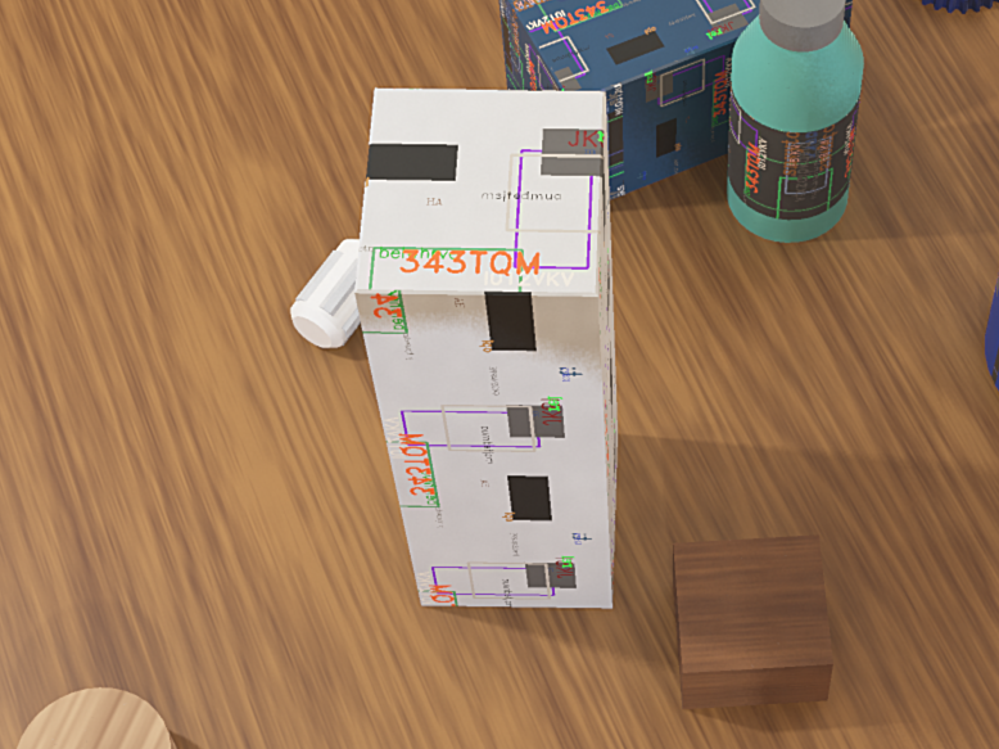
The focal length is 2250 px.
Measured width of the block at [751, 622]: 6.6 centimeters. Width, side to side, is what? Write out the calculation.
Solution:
Physical size = 6.6 cm (as stated)
No estimate is needed, so the answer is 6.6 cm.
